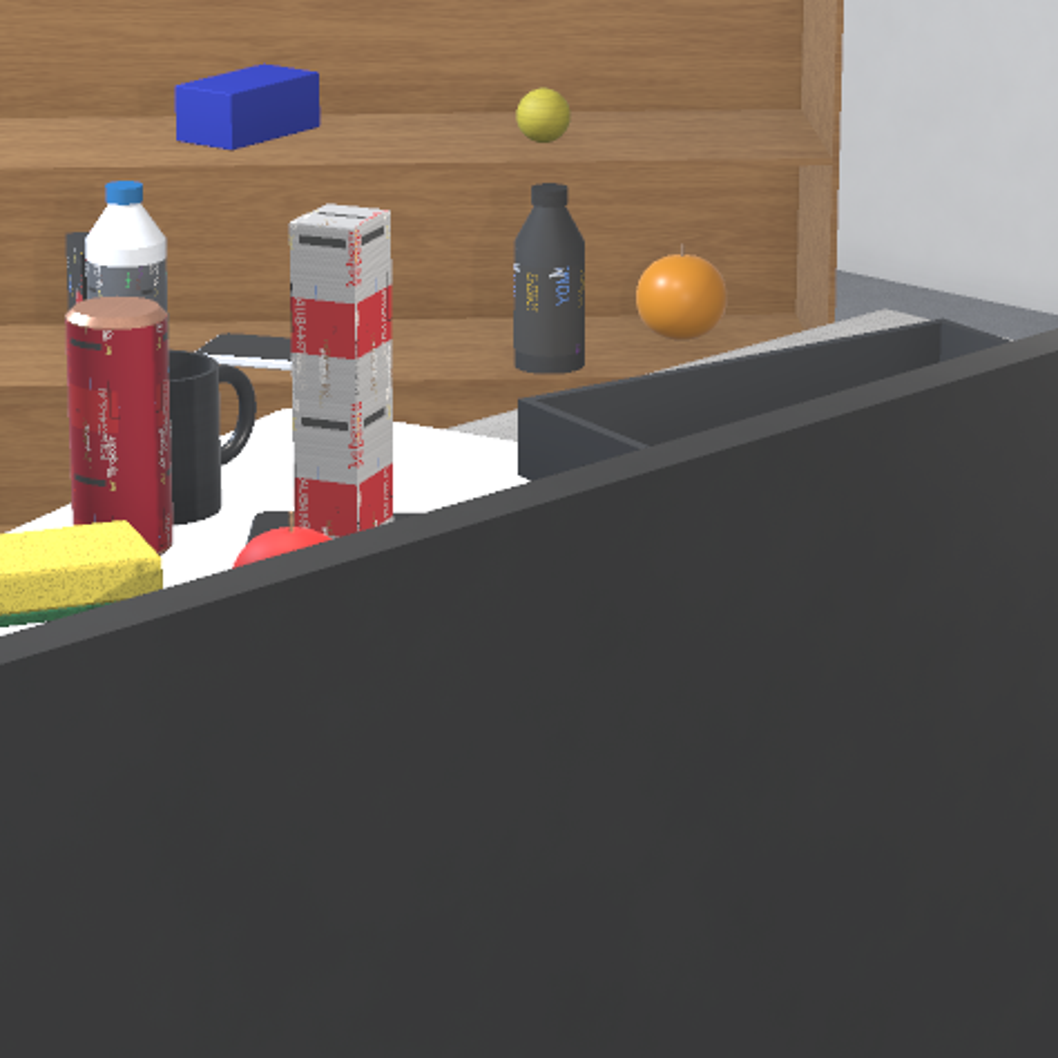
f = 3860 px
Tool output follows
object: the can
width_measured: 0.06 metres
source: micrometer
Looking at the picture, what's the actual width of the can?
0.06 metres

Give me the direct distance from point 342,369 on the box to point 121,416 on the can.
around 0.16 metres

